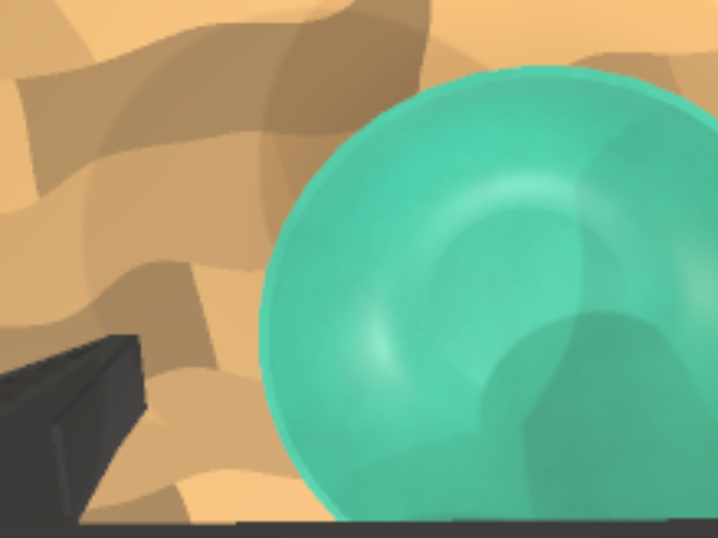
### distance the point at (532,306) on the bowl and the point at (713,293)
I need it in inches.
2.3 inches

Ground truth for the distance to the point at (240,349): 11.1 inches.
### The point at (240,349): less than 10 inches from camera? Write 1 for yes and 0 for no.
0

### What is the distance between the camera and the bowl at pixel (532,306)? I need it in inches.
10.1 inches

